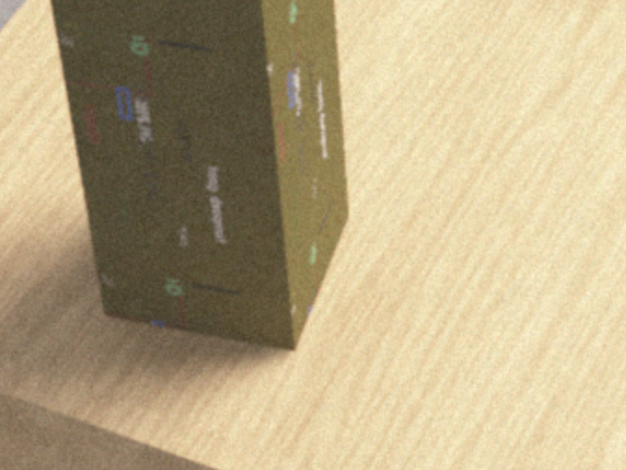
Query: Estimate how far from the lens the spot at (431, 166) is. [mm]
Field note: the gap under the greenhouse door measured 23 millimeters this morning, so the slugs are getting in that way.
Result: 968 millimeters
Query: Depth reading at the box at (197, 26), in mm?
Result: 805 millimeters
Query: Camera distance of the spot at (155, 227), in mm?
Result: 880 millimeters
